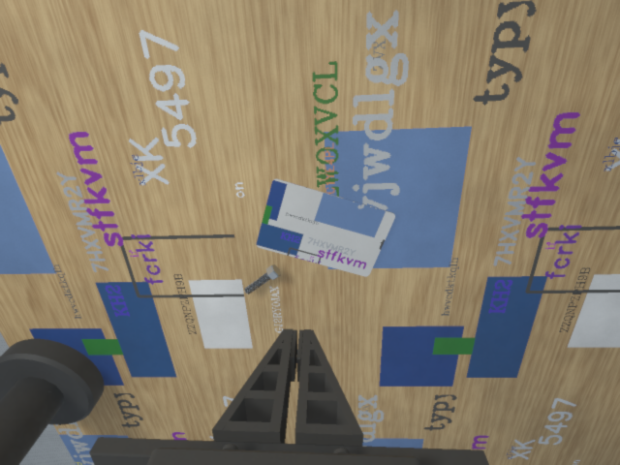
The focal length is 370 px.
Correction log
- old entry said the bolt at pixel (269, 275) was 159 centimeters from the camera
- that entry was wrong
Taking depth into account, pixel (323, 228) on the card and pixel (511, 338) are 18 centimeters apart.
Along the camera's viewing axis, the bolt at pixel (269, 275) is 26 centimeters out.
